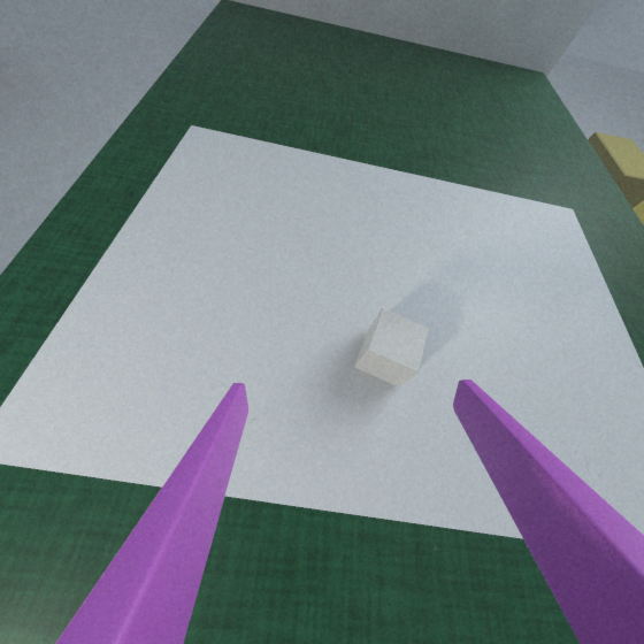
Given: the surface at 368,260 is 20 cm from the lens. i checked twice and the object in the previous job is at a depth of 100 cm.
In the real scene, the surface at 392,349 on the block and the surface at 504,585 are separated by 12 cm, point to point.
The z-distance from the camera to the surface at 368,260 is 20 cm.
